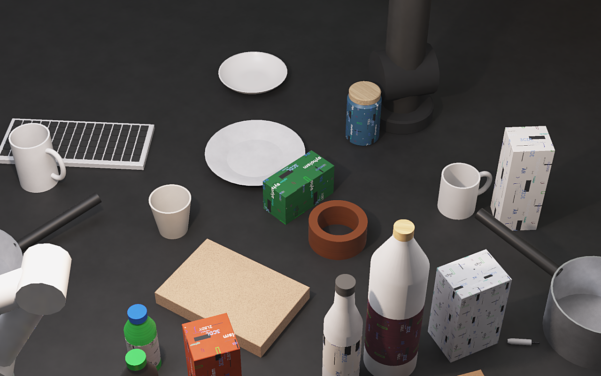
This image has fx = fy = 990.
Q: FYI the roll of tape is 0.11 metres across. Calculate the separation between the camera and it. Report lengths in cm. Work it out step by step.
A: Real size = 11.0 cm, as given
Endpoints: (308, 230), (366, 230)
Size in pixels = 366 − 308 = 58 px
Depth = focal length × real size ÷ size in pixels = 990 × 11.0 ÷ 58 = 187.8 cm
